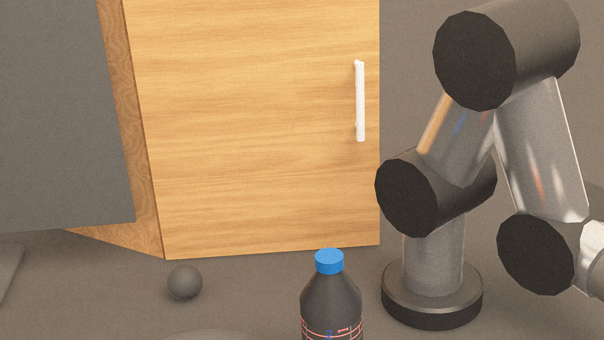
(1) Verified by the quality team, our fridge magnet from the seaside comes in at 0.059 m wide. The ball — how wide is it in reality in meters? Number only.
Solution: 0.047
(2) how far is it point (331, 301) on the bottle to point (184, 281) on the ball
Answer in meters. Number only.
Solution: 0.278
